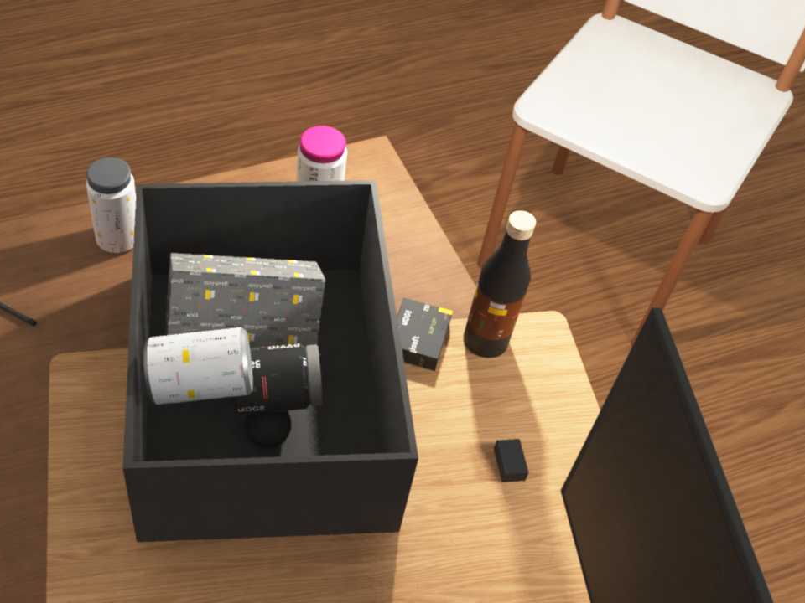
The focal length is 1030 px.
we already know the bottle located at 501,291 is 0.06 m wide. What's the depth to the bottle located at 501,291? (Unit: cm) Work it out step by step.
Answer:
True size = 6.0 cm (as stated)
Endpoints: (479, 276), (526, 291)
Size in the image = sqrt((526 - 479)^2 + (291 - 276)^2) = 49 px
Depth = focal length * true size / size in the image = 1030 * 6.0 / 49 = 126.1 cm
